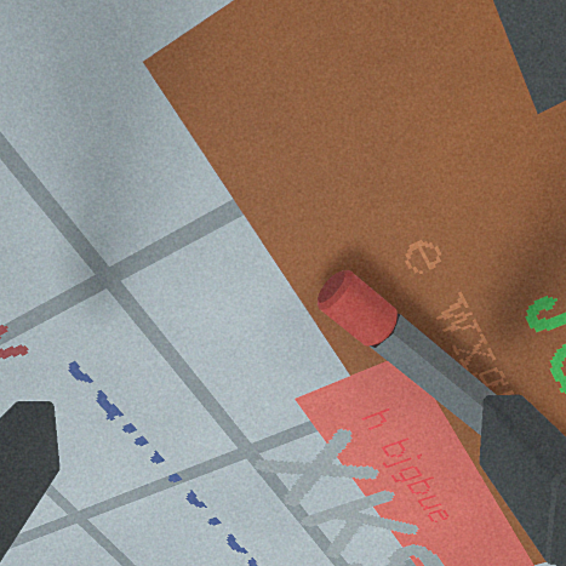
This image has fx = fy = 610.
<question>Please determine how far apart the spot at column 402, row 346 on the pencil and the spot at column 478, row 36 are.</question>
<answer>Somewhere around 5.6 centimeters.</answer>
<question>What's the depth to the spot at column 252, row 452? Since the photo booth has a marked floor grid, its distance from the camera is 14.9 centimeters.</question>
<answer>The answer is 14.9 centimeters.</answer>
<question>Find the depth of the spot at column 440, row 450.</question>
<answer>It's 14.5 centimeters away.</answer>
